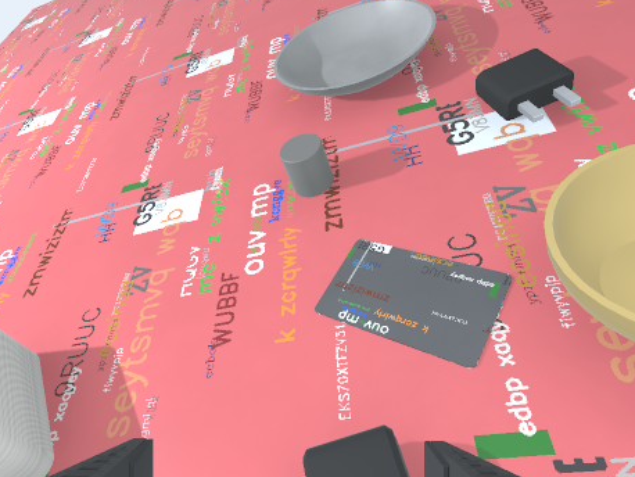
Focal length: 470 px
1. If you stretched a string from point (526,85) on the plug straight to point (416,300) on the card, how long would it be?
Estimated: 15.6 cm.
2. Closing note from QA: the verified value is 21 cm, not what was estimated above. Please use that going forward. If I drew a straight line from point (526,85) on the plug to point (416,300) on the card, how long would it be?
From what you told me, 21 cm.
